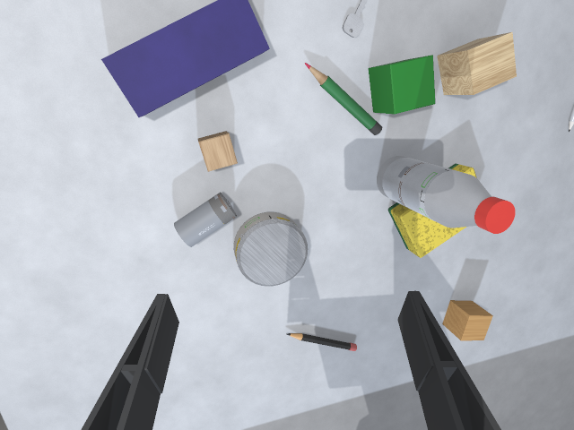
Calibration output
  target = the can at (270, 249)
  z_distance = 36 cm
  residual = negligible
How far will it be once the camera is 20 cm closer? 16 cm.
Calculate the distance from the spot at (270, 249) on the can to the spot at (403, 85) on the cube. 20.1 cm.
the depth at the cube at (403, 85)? 32.9 cm.
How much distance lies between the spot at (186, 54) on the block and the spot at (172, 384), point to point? 35.7 cm.
